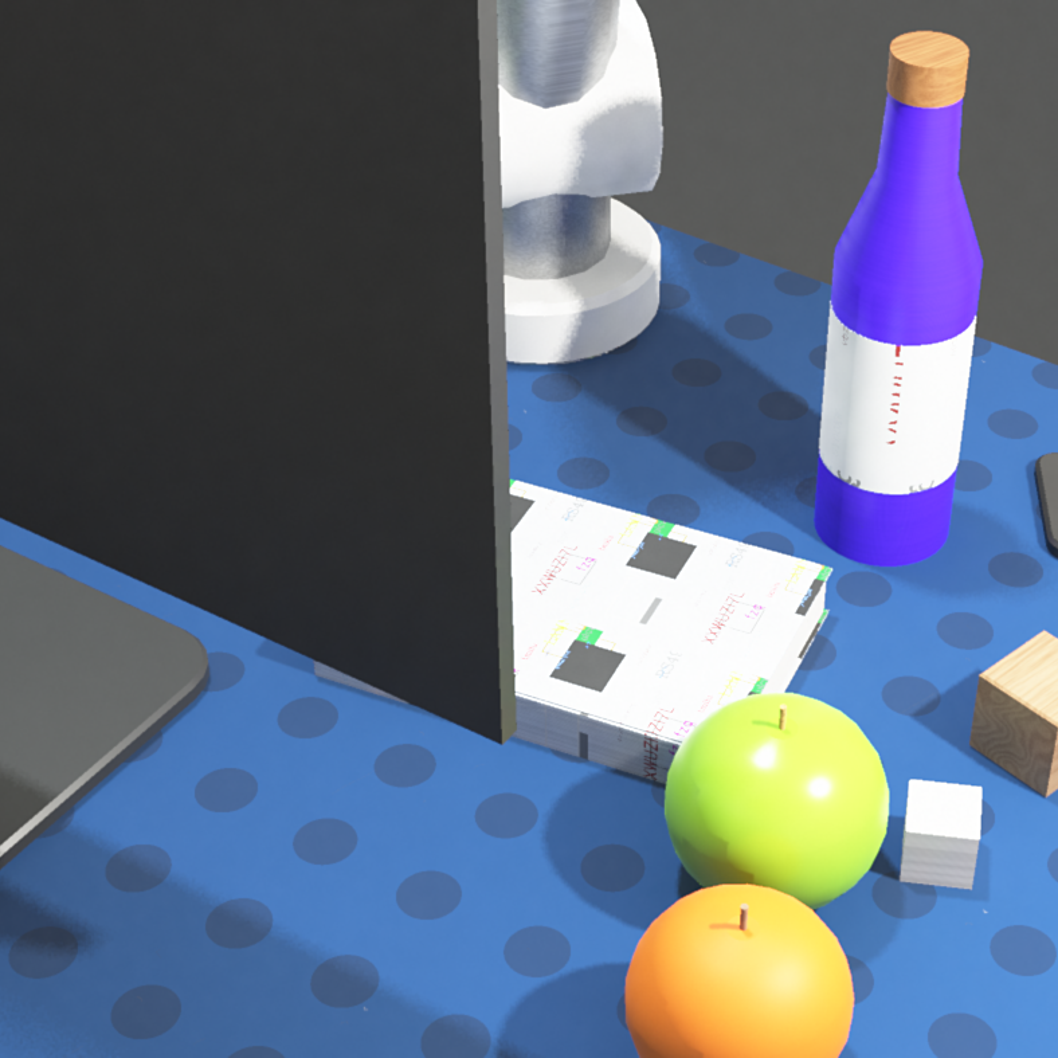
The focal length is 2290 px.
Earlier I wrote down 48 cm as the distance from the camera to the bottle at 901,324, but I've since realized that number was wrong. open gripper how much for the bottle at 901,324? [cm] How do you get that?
Depth ≈ 92.4 cm
Edge pixels: (832, 291), (976, 306)
Apparent size = √((976 - 832)² + (306 - 291)²) = 145 px
Physical size = depth × apparent size / focal length = 92.4 × 145 / 2290 = 5.9 cm
